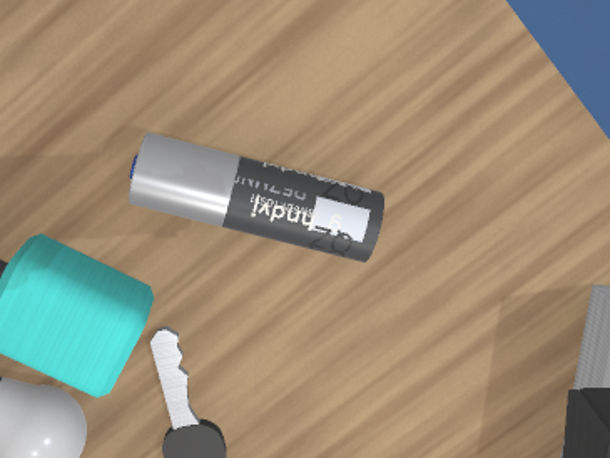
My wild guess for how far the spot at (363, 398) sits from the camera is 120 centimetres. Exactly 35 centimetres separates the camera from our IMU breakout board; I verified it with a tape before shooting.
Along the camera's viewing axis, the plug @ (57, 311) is 23 centimetres out.
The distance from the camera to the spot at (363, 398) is 27 centimetres.
